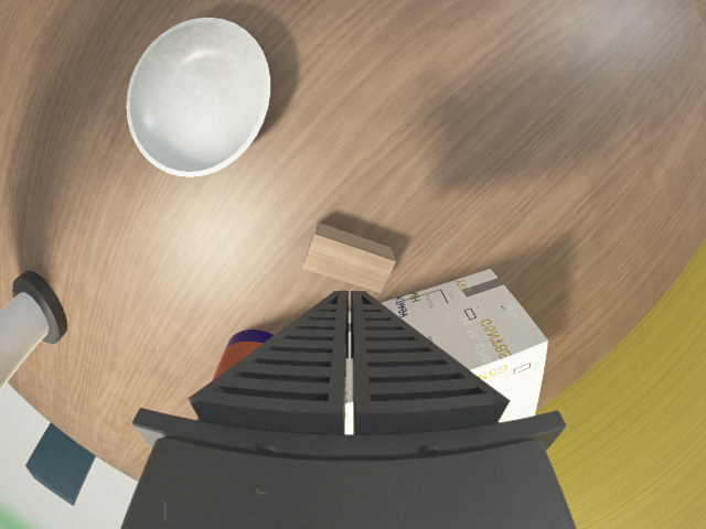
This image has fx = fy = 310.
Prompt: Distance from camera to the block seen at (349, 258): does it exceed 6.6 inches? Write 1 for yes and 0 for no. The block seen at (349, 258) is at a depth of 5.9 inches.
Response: 0

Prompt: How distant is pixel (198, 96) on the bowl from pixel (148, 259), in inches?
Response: ~4.2 inches

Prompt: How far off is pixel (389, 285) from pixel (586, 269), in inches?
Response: ~5.9 inches

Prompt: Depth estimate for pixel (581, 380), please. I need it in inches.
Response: ~13.5 inches

